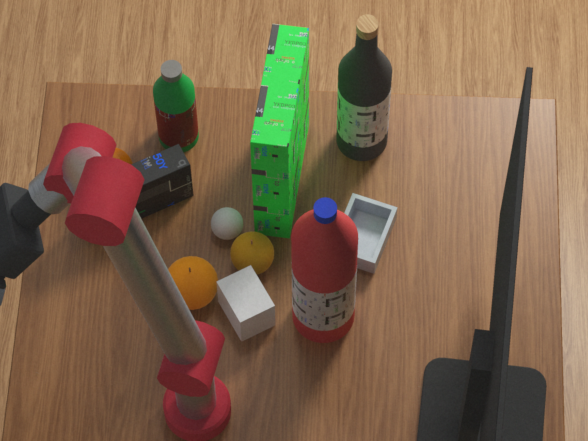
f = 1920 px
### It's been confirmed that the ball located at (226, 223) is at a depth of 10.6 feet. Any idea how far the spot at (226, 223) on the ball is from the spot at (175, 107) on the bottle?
0.7 feet

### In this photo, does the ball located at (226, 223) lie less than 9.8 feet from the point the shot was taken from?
No

